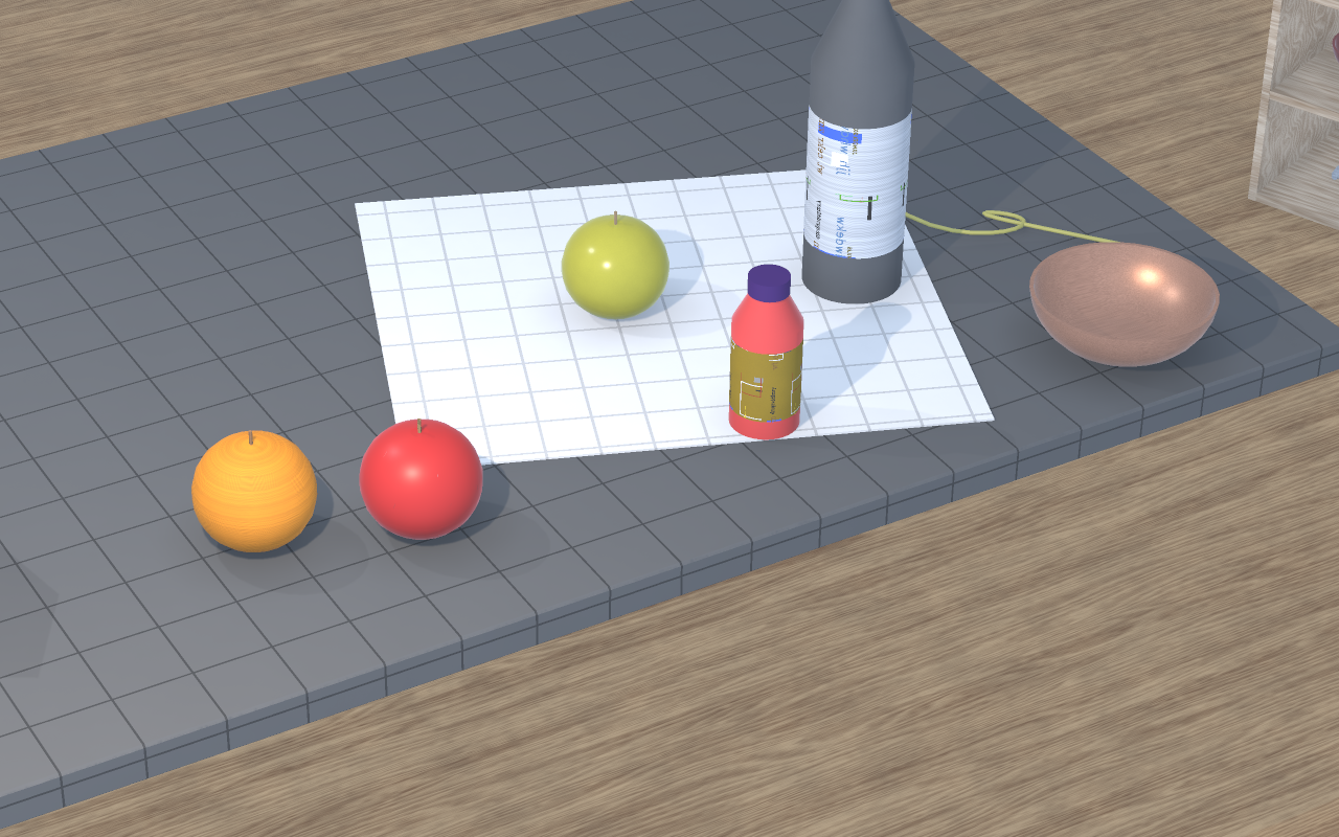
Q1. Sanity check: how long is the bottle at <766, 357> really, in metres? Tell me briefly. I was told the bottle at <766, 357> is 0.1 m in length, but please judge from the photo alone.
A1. I'd put the bottle at <766, 357> at 0.13 m.

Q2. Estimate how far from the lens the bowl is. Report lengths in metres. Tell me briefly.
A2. About 2.46 m.

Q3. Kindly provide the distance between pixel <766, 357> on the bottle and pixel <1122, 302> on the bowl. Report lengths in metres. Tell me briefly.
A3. ~0.33 m

